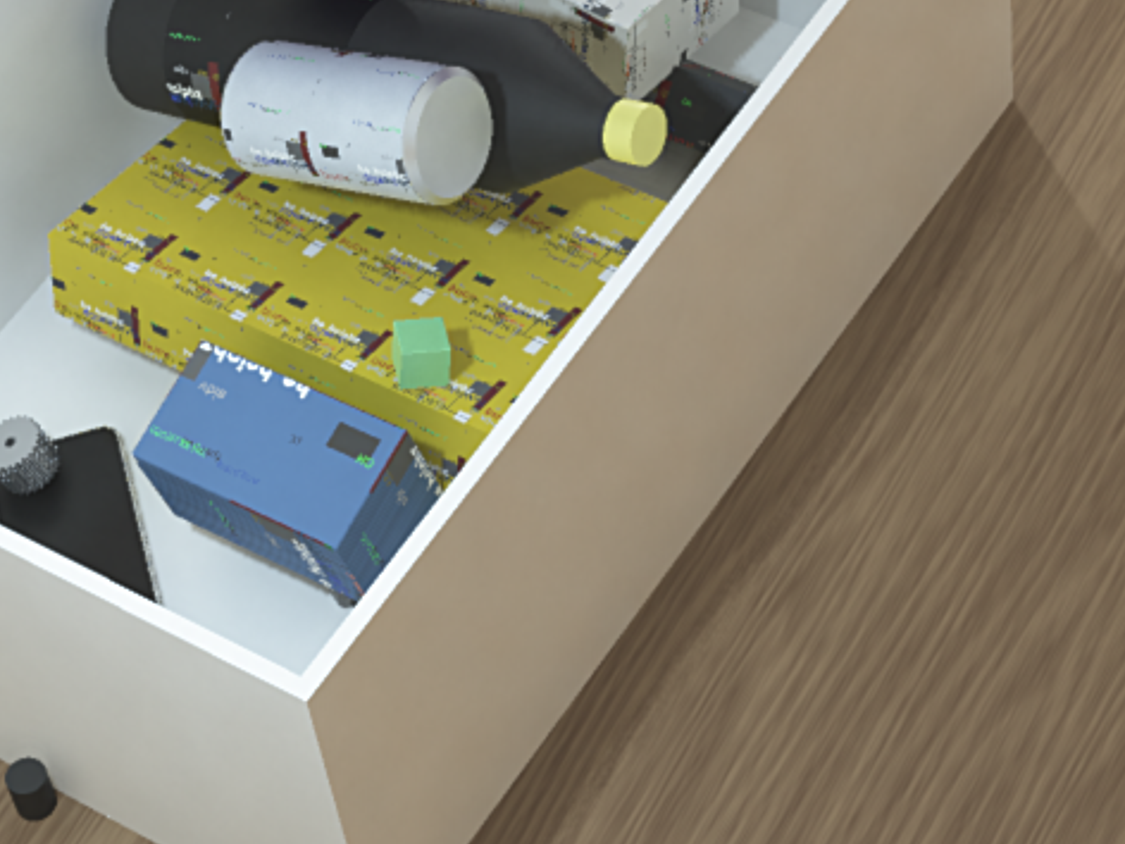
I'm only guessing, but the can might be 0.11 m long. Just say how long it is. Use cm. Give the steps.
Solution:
Depth ≈ 183.1 cm
Opposite edges: (221, 103), (490, 142)
Apparent size = √((490 - 221)² + (142 - 103)²) = 272 px
Focal length ≈ 3820 px
Real size = depth · apparent size / focal length = 183.1 · 272 / 3820 = 13.0 cm
